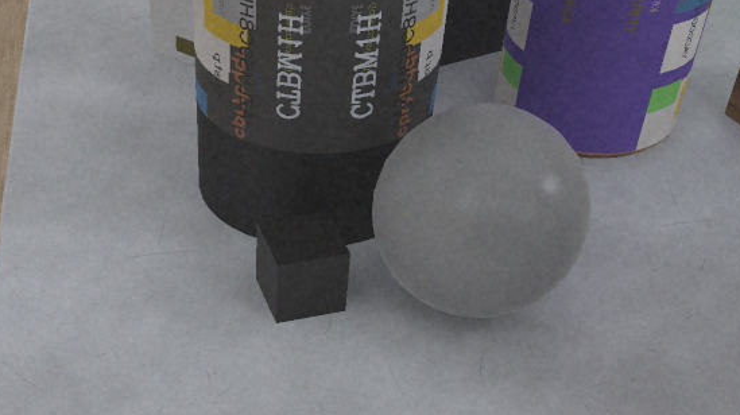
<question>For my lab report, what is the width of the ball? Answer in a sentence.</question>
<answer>Width-wise, the ball comes in at 0.07 metres.</answer>
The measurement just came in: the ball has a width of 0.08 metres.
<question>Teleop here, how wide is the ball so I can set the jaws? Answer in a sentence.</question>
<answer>The ball measures 0.08 metres across.</answer>
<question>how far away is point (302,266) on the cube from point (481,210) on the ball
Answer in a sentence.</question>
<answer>A string stretched from point (481,210) on the ball to point (302,266) on the cube would measure 0.07 metres.</answer>
